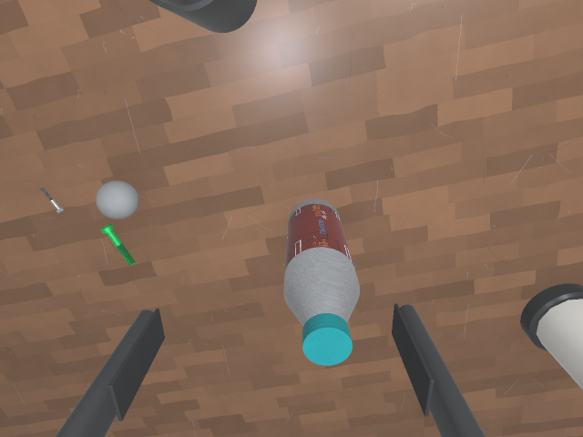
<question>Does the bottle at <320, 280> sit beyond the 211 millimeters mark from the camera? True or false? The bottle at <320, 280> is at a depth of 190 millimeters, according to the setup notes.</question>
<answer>false</answer>
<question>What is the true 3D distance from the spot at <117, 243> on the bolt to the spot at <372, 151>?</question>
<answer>242 millimeters</answer>
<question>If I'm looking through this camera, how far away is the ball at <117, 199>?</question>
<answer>268 millimeters</answer>
